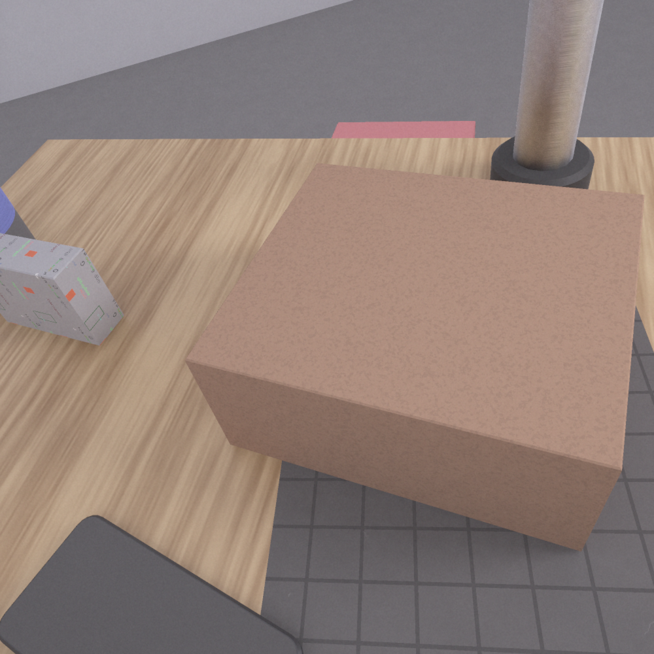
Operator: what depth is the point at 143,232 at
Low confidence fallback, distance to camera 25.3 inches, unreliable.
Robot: around 19.4 inches
